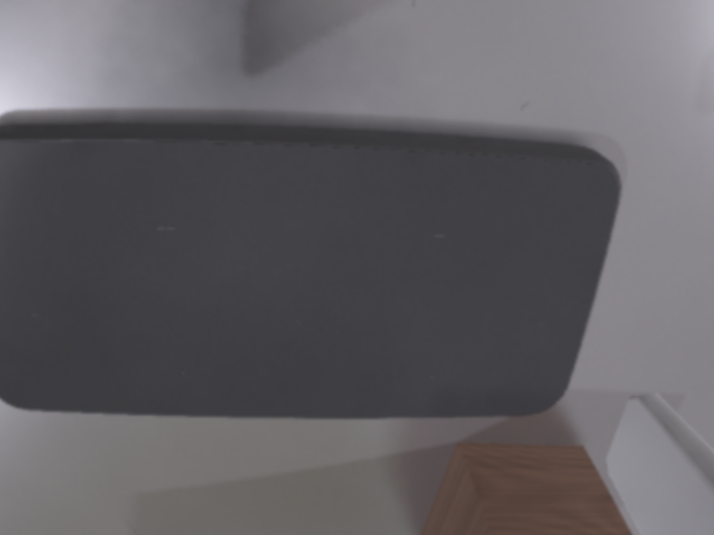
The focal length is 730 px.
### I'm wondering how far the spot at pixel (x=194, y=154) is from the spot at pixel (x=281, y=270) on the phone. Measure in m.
0.033 metres

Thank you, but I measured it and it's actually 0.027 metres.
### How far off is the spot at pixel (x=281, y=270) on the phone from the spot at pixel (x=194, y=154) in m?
0.027 metres

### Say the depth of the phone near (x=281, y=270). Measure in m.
0.134 metres

